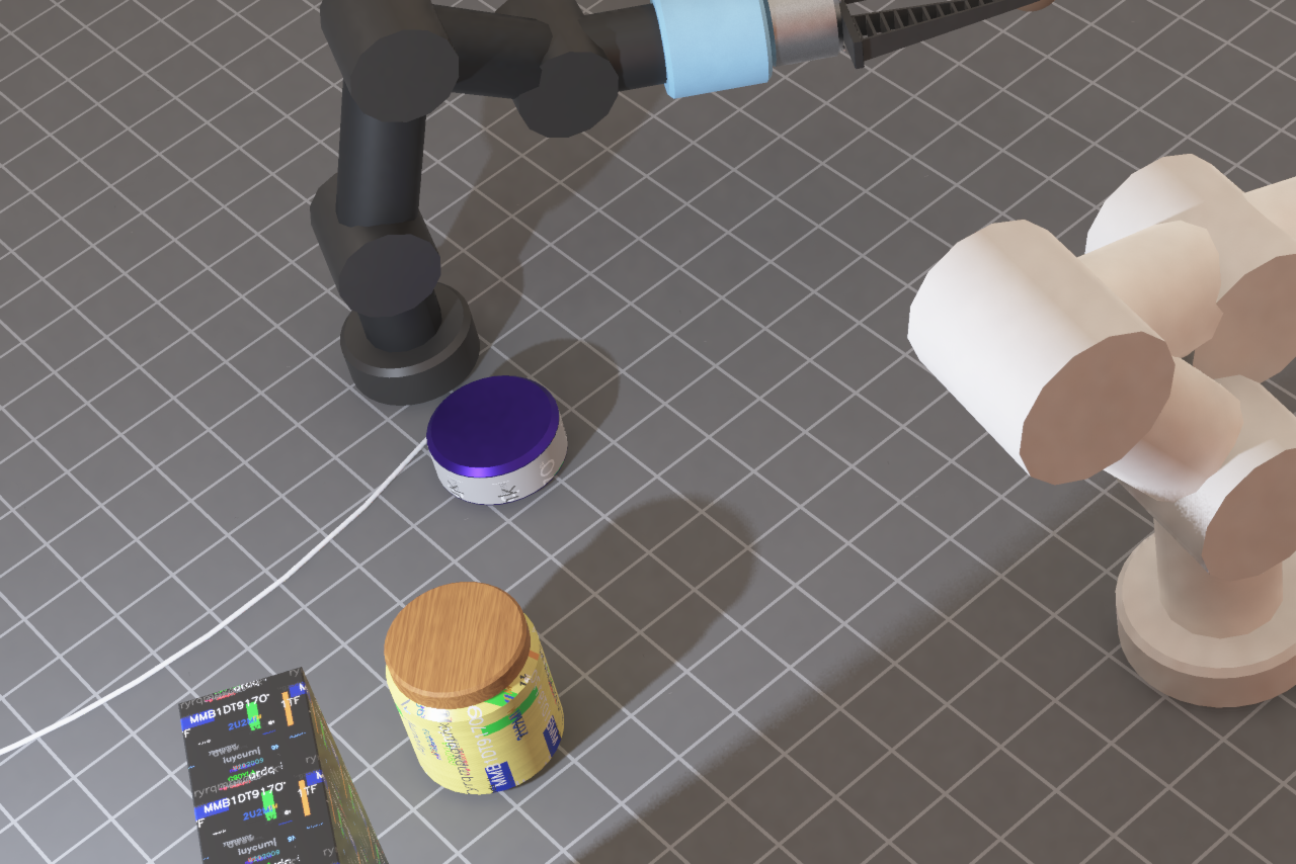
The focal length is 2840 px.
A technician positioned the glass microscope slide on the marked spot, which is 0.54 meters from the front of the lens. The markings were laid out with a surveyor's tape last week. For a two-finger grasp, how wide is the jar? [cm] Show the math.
Distance ≈ 158.0 cm
Edges: (401, 716), (545, 658)
Span in the image = √((545 - 401)² + (716 - 658)²) = 155 px
Real span = distance × span in the image / focal length = 158.0 × 155 / 2840 = 8.6 cm
